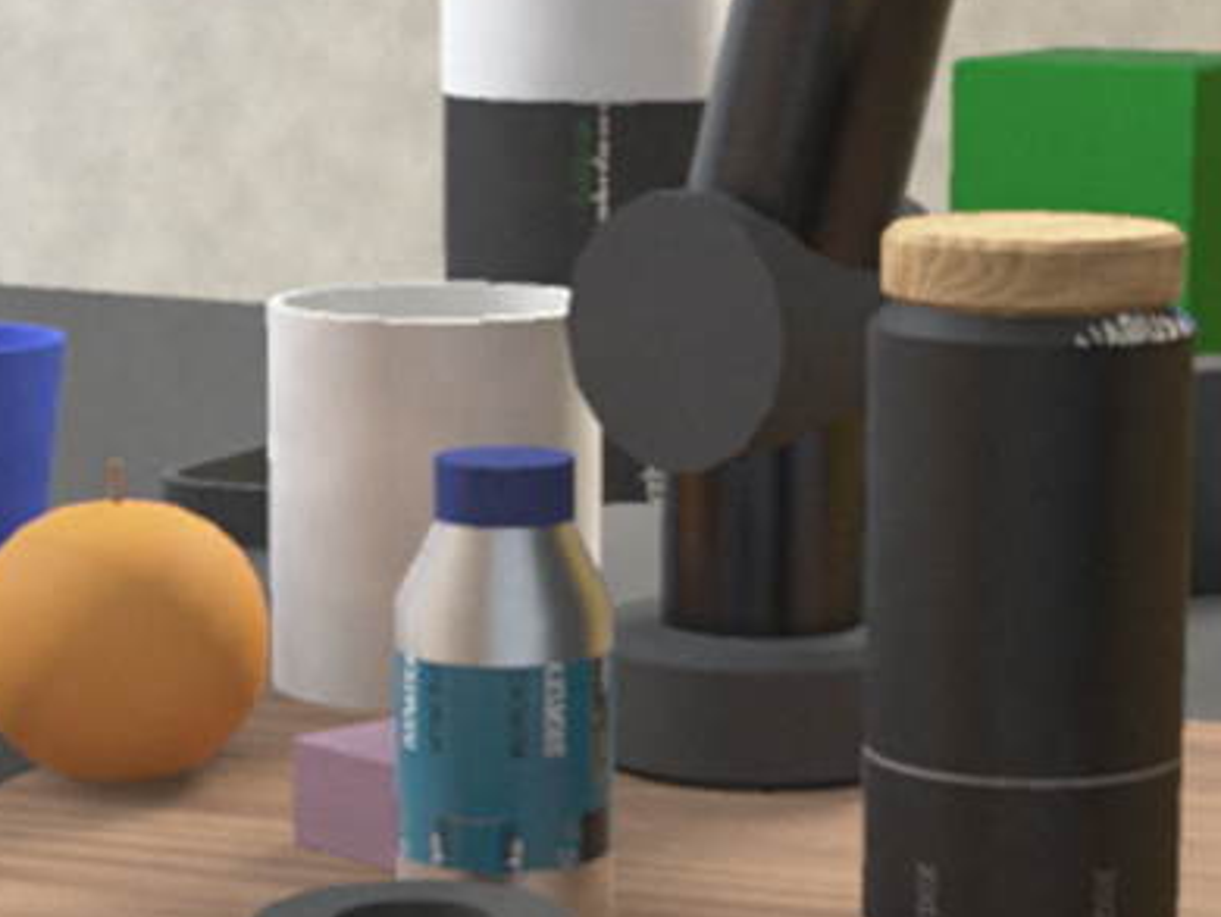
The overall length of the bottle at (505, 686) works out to 91mm.
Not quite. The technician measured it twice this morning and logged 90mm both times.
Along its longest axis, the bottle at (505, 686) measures 90mm.
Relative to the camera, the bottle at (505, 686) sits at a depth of 824mm.
